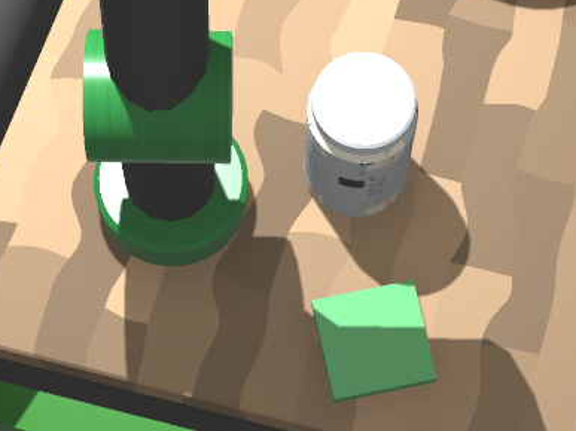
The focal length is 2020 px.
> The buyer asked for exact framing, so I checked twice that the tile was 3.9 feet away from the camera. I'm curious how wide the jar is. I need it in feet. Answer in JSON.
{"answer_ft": 0.2}
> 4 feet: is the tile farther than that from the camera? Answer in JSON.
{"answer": false}
